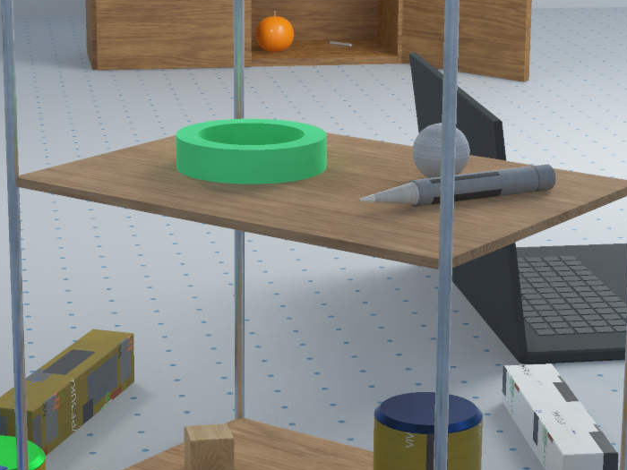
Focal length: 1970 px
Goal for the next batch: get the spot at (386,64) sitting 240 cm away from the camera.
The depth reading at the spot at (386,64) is 331 cm.
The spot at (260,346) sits 184 cm from the camera.
